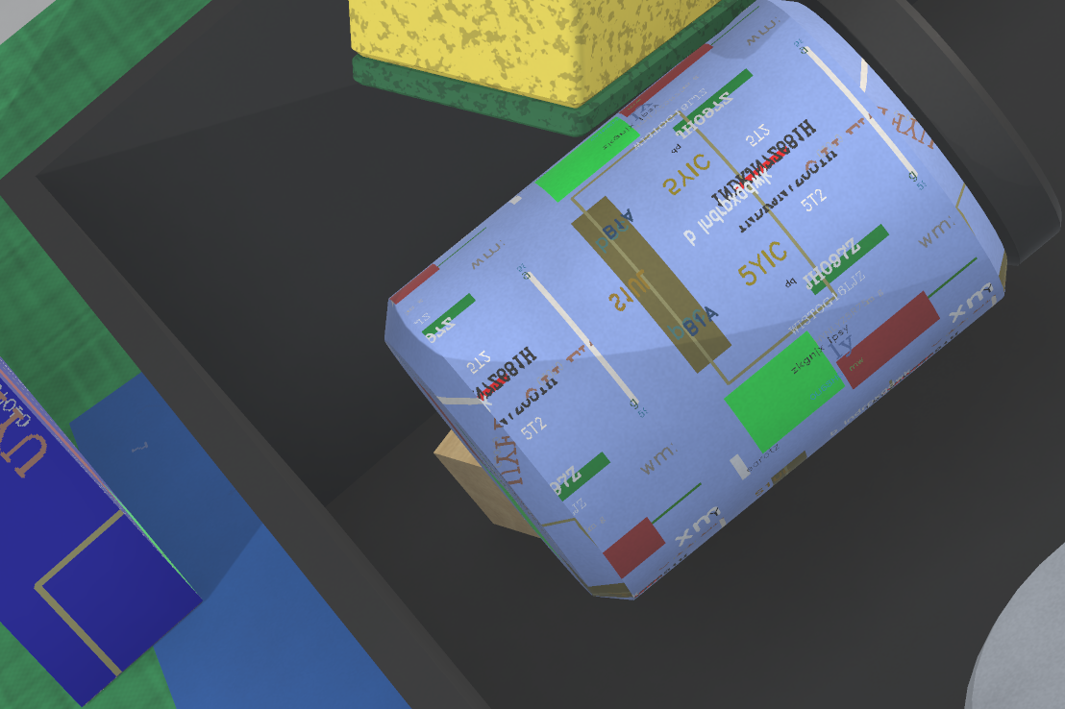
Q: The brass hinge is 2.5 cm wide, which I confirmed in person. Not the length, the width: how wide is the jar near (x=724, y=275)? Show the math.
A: Depth ≈ 114.8 cm
Endpoints: (605, 122), (851, 421)
Size in the image = √((851 - 605)² + (421 - 122)²) = 387 px
Focal length ≈ 5560 px
Actual size = depth · size in the image / focal length = 114.8 · 387 / 5560 = 8.0 cm
